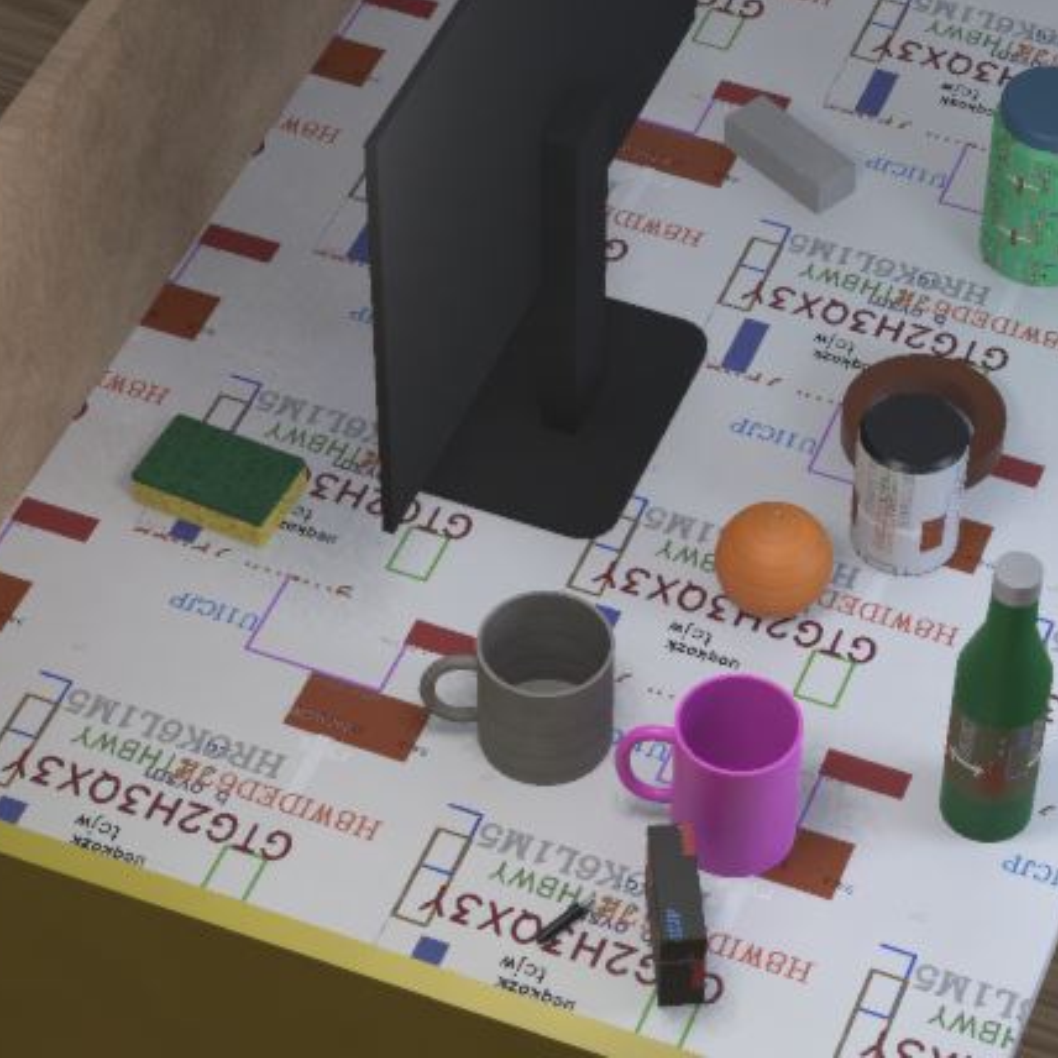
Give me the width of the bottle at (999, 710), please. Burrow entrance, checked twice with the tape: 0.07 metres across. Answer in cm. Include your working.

Distance from the camera ≈ 231.8 cm
Edge pixels: (953, 690), (1048, 703)
Size in pixels = √((1048 − 953)² + (703 − 690)²) = 96 px
Focal length ≈ 3770 px
True size = distance from the camera × size in pixels / focal length = 231.8 × 96 / 3770 = 5.9 cm
